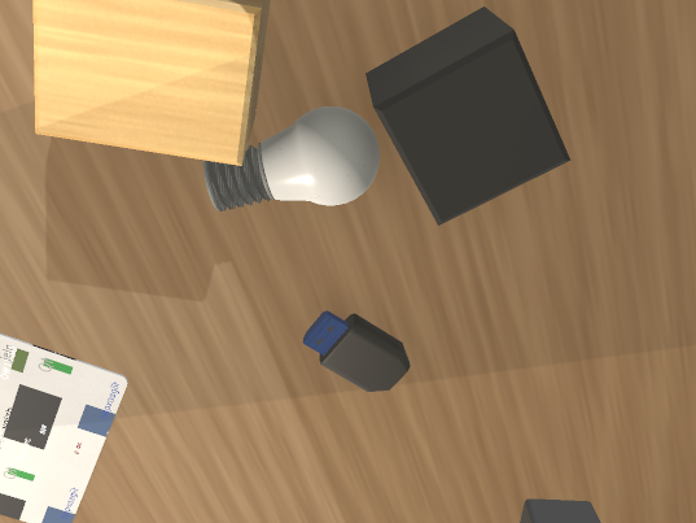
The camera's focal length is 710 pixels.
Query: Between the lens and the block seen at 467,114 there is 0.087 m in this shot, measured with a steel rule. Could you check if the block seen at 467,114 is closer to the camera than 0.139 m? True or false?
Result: true
